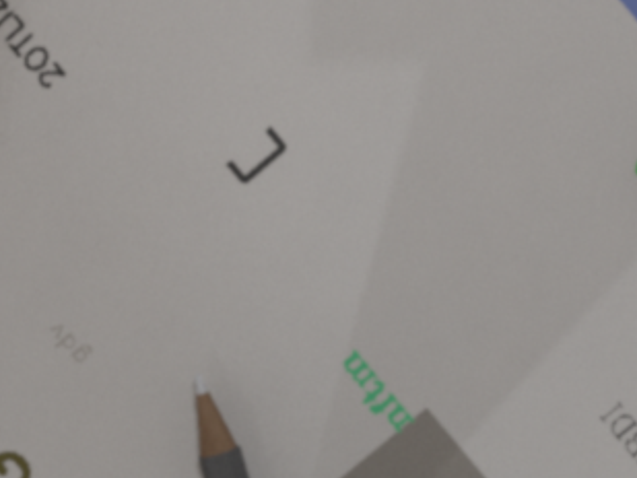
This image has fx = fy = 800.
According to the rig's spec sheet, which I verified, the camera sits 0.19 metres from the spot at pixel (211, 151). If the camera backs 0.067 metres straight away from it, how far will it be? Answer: 0.257 metres
